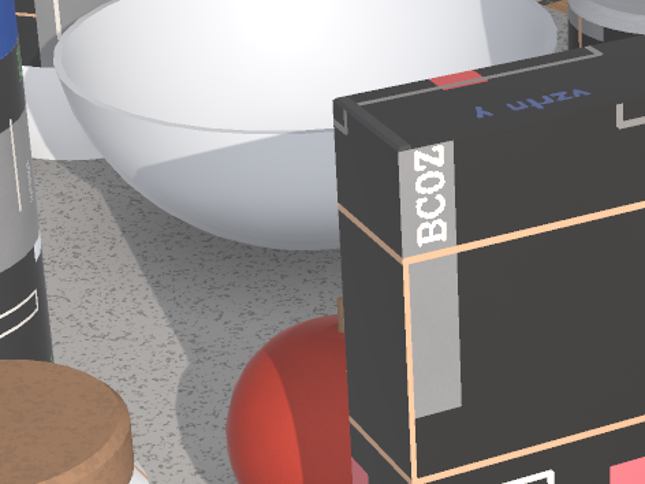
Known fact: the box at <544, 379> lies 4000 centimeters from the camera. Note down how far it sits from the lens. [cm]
I think there's been a mix-up: it looks like 56.6 centimeters, not 4000 centimeters.

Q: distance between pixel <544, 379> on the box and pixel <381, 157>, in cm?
7.2 centimeters.

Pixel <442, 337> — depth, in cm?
54.9 centimeters.

